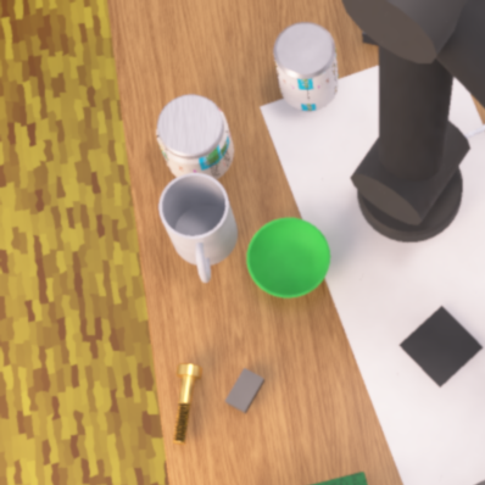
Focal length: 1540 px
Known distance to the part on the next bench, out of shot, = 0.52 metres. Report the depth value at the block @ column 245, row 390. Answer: approximately 1.83 metres
